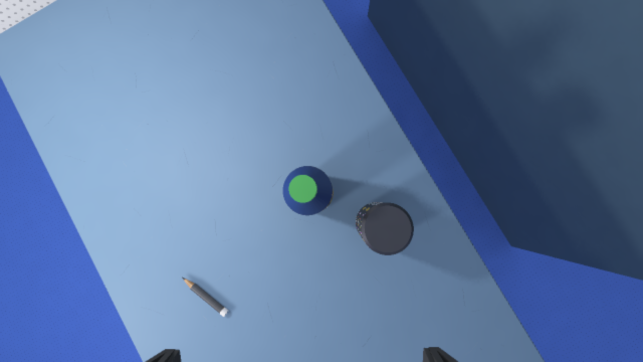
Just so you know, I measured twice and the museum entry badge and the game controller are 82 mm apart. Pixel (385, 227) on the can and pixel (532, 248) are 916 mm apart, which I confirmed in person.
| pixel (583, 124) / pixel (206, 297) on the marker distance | 757 mm |
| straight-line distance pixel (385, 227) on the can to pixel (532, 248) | 916 mm |
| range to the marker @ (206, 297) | 504 mm |
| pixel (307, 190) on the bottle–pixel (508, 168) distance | 810 mm |
